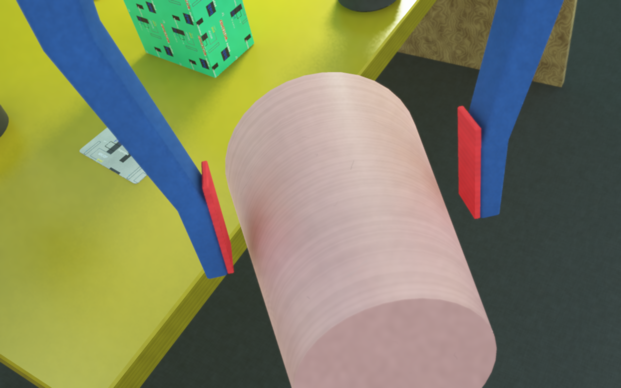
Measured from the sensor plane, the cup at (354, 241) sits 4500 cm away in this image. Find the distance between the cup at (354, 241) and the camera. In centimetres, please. 4500 cm can't be right. It looks like about 16 cm.
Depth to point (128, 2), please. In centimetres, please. Roughly 65 cm
